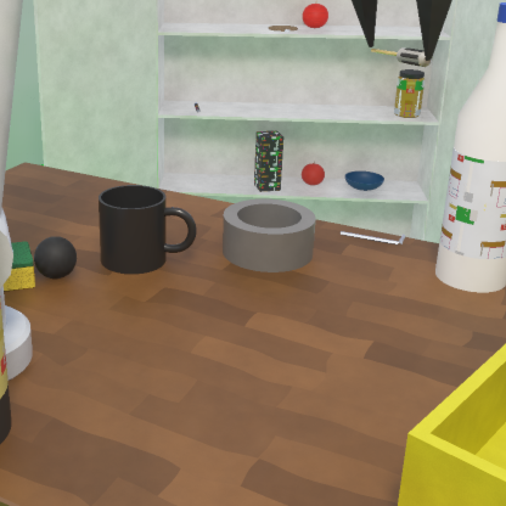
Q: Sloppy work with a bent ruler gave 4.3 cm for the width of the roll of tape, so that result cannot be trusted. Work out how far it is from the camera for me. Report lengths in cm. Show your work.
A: True size: about 10.5 cm
Edge pixels: (222, 232), (313, 239)
Size in pixels = sqrt((313 - 222)^2 + (239 - 232)^2) = 91 px
Focal length: about 780 px
Distance = focal length * true size / size in pixels = 780 * 10.5 / 91 = 90.0 cm
